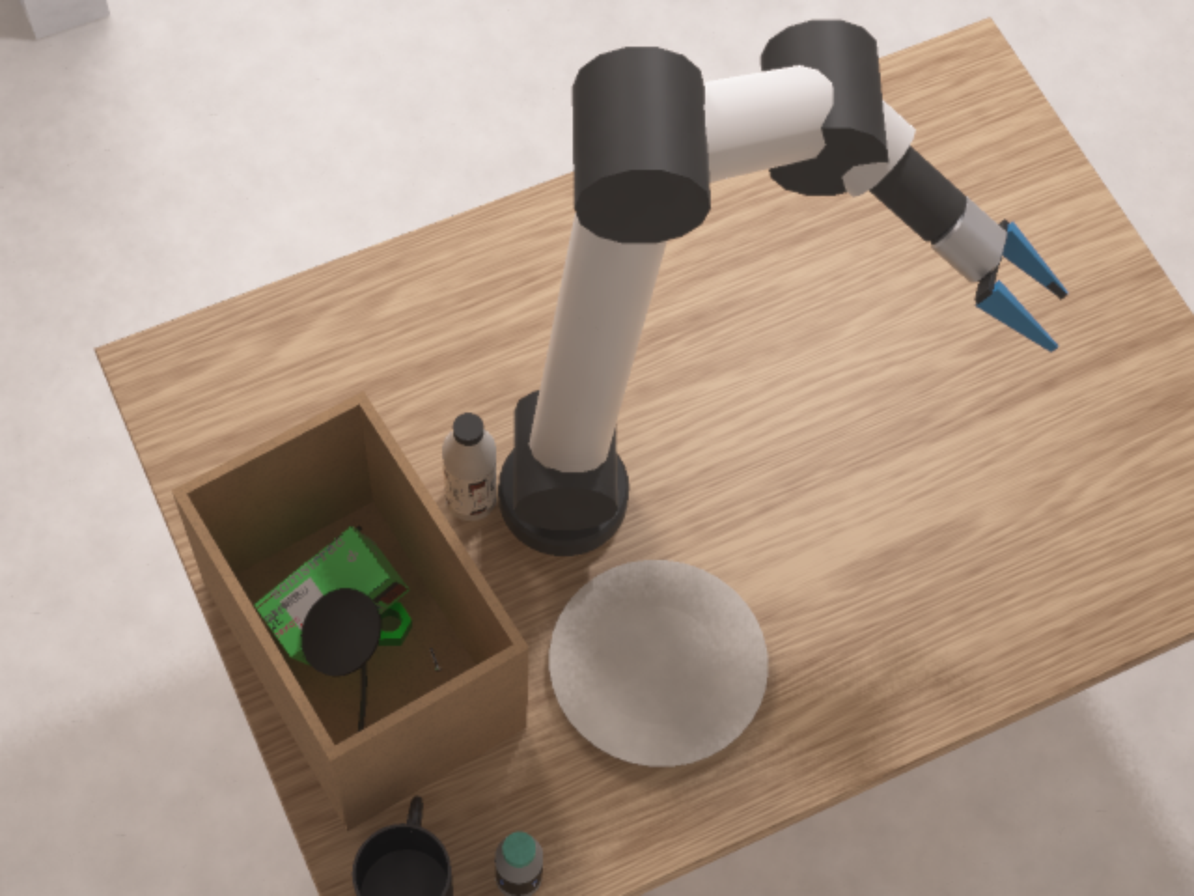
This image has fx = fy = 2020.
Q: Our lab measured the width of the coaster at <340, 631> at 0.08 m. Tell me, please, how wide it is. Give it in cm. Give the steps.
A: Real size = 8.0 cm (from the question)
So the width is 8.0 cm.
